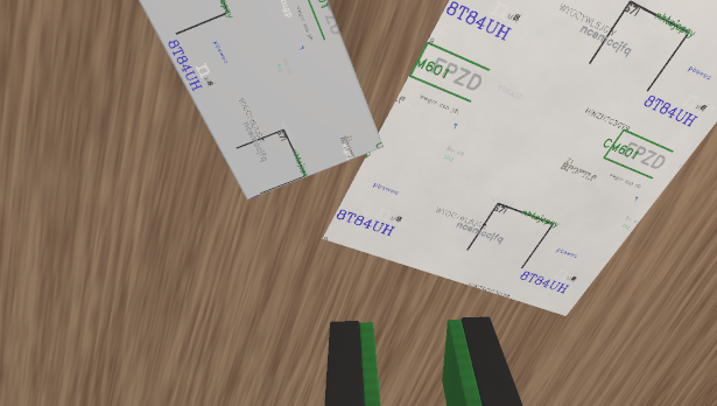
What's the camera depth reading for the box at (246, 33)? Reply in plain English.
0.279 m.
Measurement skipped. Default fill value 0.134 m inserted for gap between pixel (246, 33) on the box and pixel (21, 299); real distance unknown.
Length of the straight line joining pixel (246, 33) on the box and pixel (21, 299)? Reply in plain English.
Roughly 0.28 m in a straight line.
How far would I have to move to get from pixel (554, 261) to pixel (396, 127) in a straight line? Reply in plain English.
Around 0.169 m.
